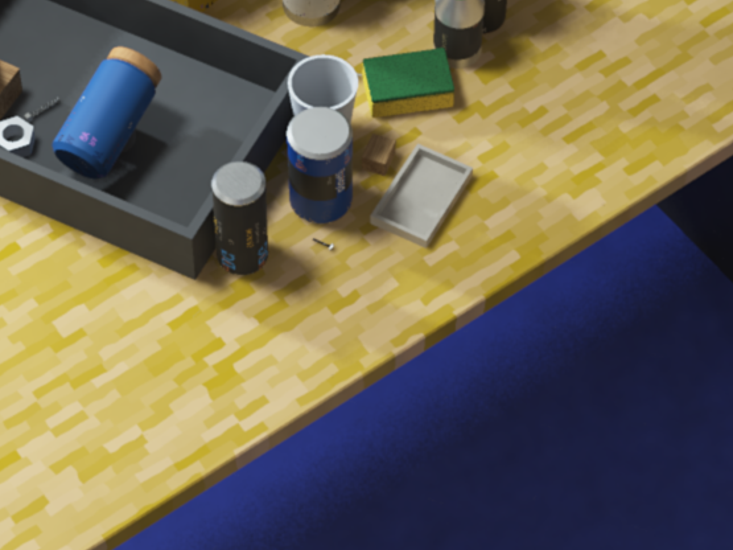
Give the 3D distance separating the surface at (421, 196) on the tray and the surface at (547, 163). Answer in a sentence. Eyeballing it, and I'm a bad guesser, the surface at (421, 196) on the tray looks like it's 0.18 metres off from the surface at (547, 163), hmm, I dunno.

A straight line from the surface at (421, 196) on the tray to the surface at (547, 163) would be 0.14 metres long.

